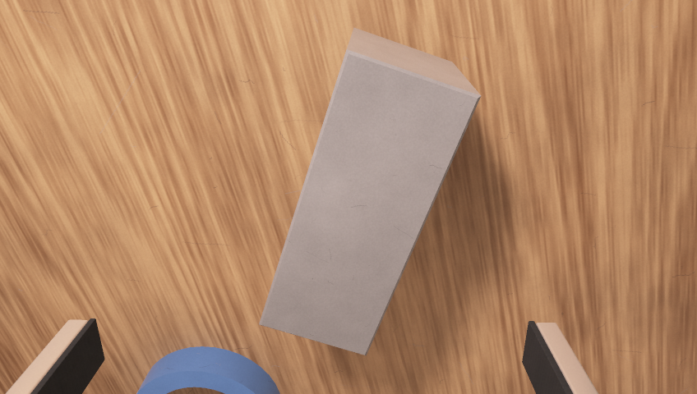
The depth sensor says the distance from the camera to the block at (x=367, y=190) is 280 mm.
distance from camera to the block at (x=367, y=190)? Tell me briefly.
Based on your figure, 280 mm.
